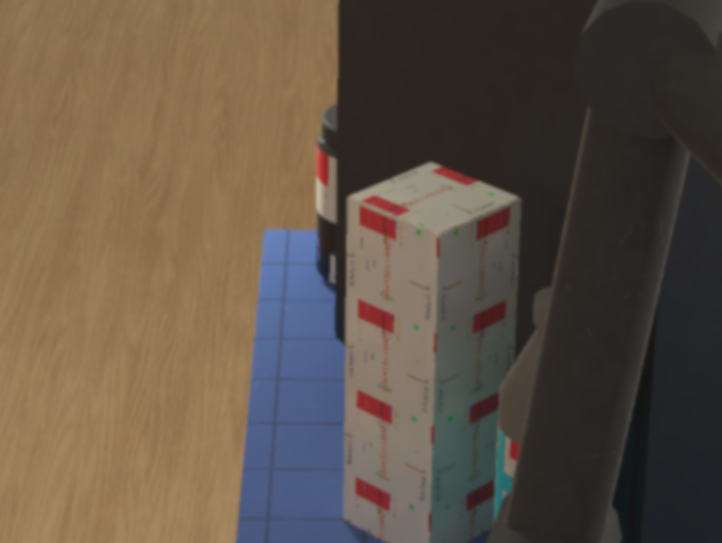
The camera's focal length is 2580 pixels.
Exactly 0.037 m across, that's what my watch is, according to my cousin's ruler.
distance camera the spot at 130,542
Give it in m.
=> 2.631 m.
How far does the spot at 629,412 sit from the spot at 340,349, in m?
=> 0.512 m.
